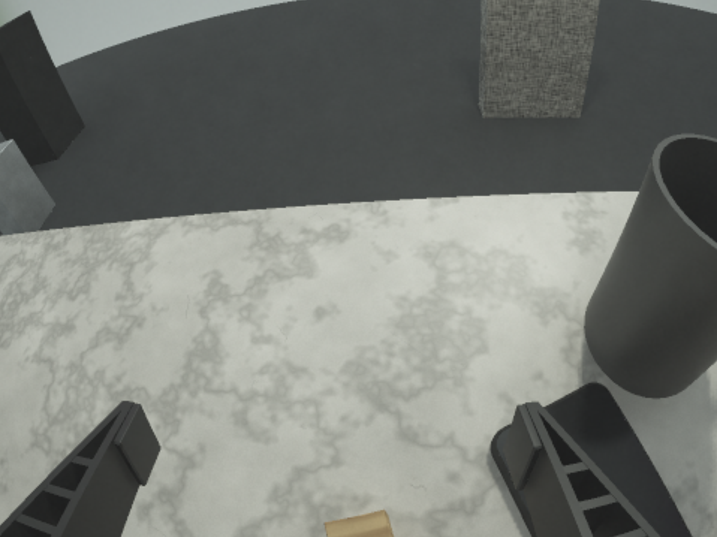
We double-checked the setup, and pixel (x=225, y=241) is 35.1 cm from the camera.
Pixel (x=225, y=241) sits 35.1 cm from the camera.
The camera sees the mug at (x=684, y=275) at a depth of 15 cm.
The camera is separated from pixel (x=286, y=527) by 20.5 cm.
